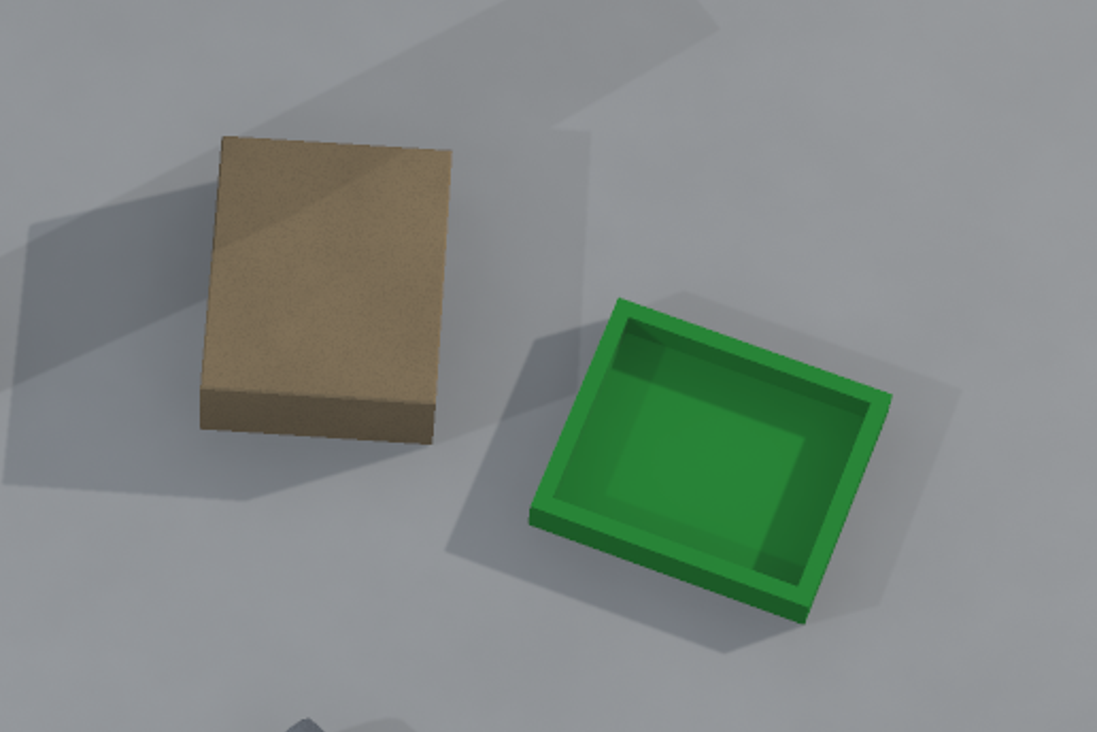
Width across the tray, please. 0.1 meters
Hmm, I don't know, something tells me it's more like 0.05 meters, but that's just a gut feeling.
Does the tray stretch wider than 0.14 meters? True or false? false
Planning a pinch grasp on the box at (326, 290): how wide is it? 0.08 meters
